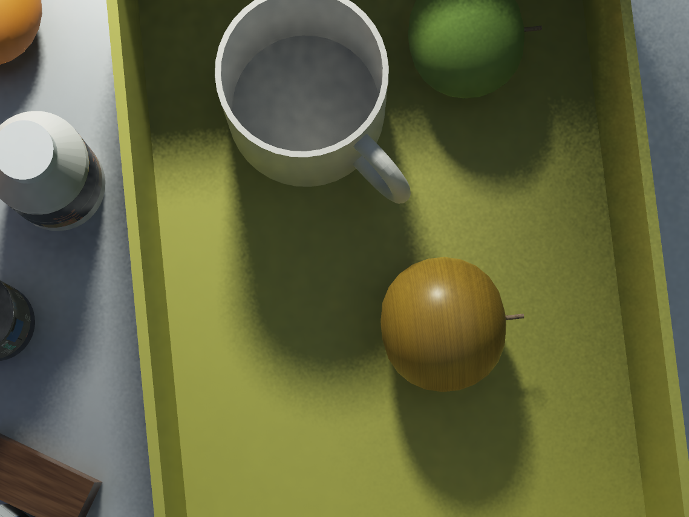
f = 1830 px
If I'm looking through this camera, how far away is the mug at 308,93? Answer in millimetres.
1022 mm
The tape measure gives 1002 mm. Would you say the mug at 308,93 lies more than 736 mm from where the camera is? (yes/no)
yes
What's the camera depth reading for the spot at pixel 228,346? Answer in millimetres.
990 mm
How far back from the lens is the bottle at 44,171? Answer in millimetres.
894 mm
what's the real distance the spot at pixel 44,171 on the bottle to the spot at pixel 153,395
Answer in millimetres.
123 mm
